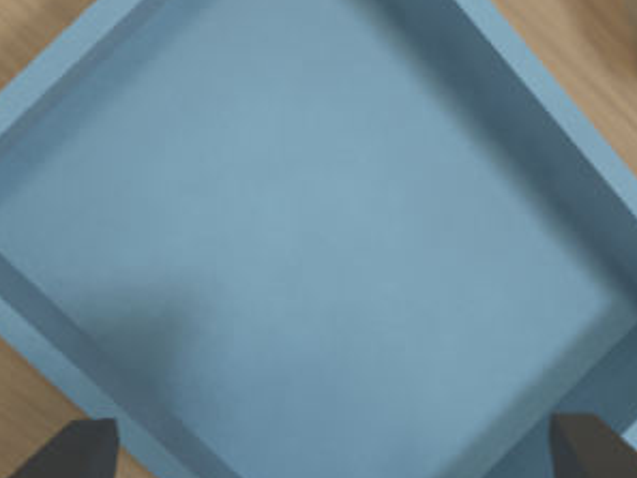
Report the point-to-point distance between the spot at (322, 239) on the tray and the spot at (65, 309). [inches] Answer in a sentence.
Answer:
In the real scene, the spot at (322, 239) on the tray and the spot at (65, 309) are separated by 2.1 in, point to point.
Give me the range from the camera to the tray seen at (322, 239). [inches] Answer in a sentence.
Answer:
In camera coordinates, the tray seen at (322, 239) has a depth of 7.9 in.
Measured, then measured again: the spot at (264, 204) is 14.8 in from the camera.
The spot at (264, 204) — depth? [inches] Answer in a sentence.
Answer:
The z-distance from the camera to the spot at (264, 204) is 14.8 in.
